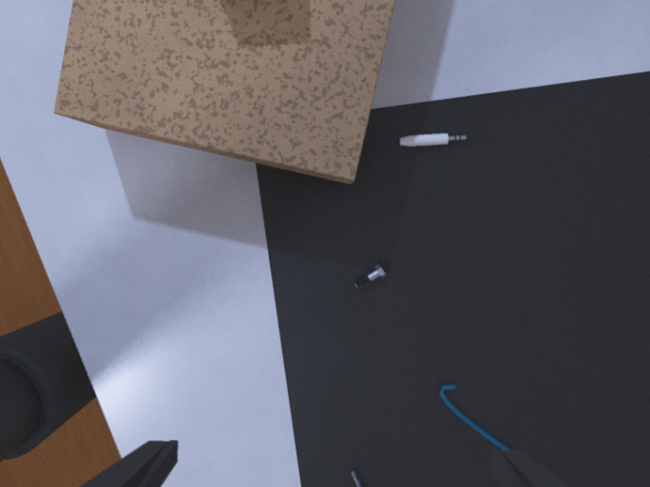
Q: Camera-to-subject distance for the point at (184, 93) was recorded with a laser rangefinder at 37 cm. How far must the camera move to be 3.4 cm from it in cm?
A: 33.6
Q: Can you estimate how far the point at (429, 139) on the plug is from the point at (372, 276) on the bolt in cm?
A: 13.7
